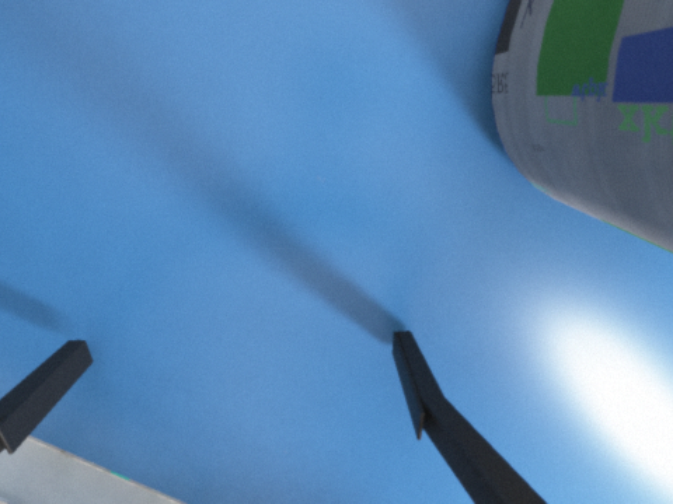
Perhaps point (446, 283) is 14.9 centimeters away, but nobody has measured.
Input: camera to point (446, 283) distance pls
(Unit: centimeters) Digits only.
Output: 10.8
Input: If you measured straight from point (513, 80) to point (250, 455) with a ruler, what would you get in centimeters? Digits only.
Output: 15.9
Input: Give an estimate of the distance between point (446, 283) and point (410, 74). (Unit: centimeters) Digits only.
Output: 6.1
